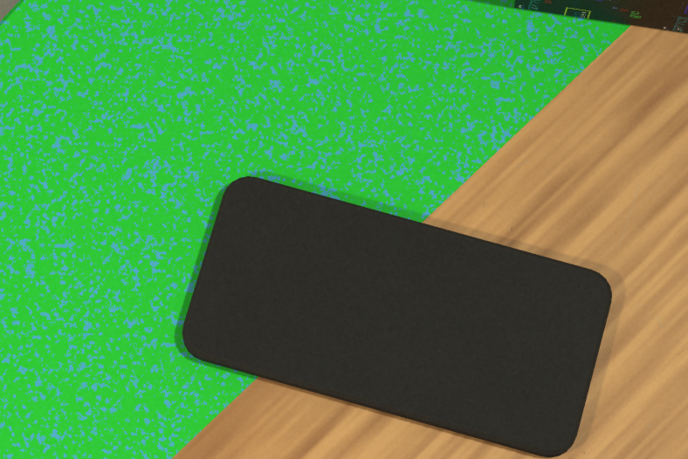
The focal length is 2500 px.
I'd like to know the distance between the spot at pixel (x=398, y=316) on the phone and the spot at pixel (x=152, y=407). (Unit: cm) 9.9 cm
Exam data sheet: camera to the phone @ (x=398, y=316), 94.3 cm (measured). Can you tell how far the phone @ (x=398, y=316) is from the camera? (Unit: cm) 94.3 cm
